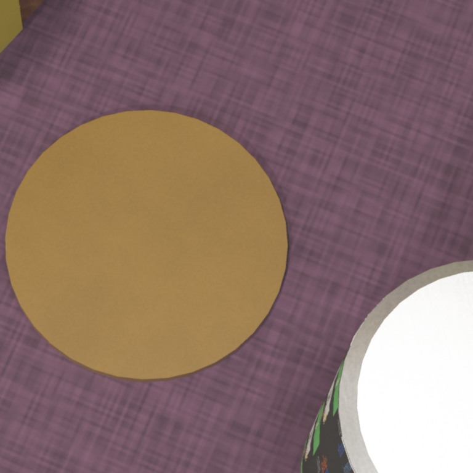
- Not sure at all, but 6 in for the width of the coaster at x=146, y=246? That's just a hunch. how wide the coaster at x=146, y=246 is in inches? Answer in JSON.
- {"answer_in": 3}
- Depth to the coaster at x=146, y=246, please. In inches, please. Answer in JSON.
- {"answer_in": 21}
